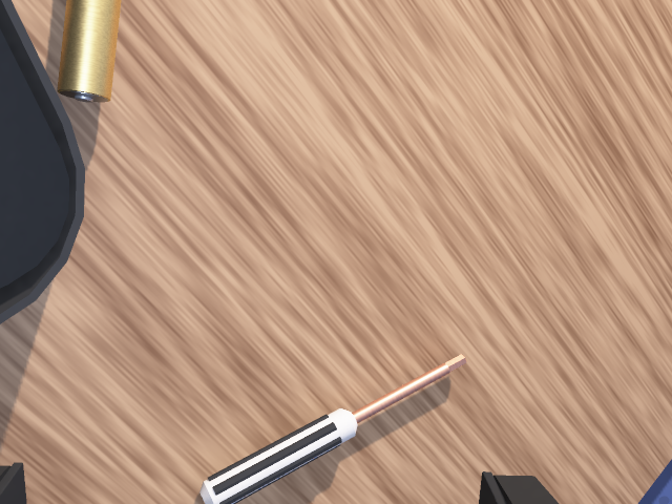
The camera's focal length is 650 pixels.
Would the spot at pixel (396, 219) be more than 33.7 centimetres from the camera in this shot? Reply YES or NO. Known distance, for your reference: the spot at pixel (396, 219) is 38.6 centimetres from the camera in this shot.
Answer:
YES.
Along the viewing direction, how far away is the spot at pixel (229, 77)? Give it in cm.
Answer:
34 centimetres.
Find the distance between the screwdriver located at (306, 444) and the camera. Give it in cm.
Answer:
35.3 centimetres from the camera.
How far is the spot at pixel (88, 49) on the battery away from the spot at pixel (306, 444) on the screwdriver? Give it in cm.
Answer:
It comes to 22.8 centimetres.
